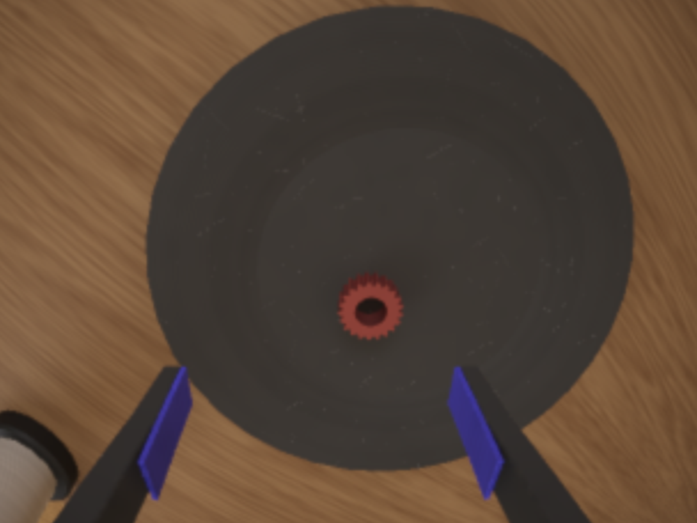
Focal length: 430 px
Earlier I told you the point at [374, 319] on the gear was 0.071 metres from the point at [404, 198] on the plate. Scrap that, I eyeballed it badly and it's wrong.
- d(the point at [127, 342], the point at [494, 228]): 0.215 metres
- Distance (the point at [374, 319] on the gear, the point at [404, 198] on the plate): 0.062 metres
